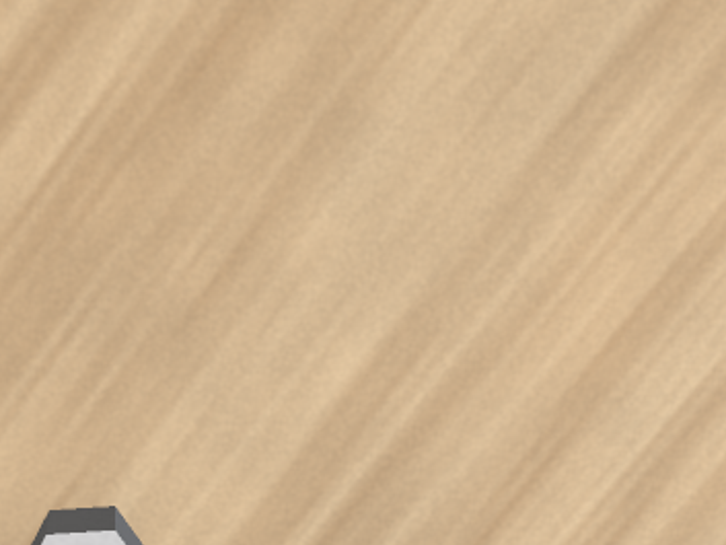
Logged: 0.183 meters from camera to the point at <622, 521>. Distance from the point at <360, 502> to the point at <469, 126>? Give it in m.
0.046

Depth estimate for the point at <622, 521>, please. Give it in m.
0.183

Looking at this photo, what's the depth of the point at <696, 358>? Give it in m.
0.179

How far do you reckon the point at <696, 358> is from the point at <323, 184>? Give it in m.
0.049

